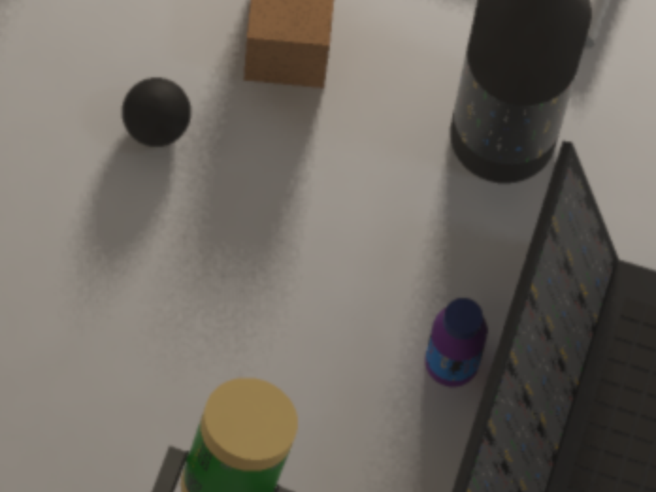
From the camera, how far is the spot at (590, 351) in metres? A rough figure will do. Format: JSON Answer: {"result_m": 2.9}
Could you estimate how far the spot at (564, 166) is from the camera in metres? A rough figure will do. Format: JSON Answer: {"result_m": 2.7}
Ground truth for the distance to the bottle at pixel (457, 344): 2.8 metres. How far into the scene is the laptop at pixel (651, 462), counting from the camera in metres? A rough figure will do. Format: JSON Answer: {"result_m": 2.8}
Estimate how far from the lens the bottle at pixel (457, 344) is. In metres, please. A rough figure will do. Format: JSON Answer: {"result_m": 2.8}
